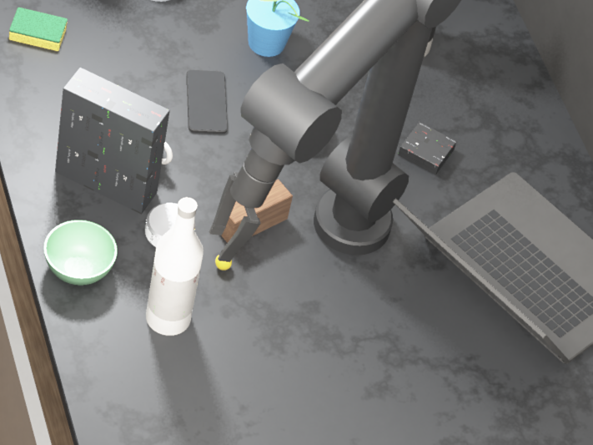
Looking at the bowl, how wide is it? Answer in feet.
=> 0.4 feet
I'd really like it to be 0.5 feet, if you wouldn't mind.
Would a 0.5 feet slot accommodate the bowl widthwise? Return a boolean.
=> True
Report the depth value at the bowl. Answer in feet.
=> 12.3 feet
